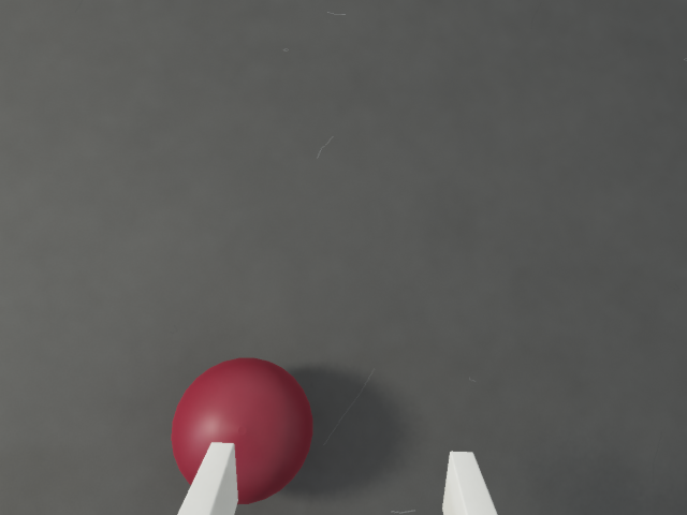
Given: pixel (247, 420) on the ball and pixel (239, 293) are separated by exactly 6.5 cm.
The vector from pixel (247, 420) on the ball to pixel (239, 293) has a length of 6.5 cm.
